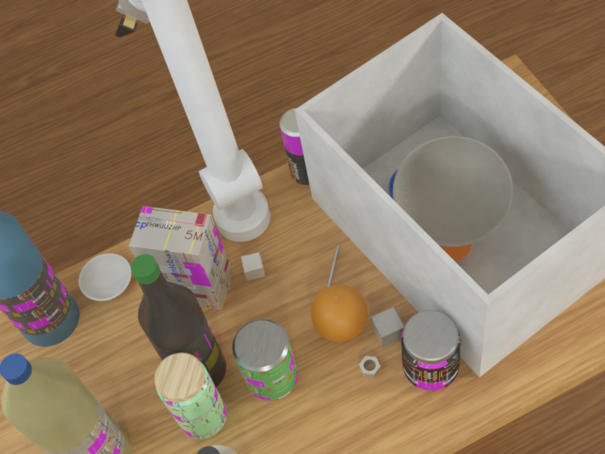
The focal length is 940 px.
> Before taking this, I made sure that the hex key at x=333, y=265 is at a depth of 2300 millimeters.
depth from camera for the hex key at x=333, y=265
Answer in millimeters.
2300
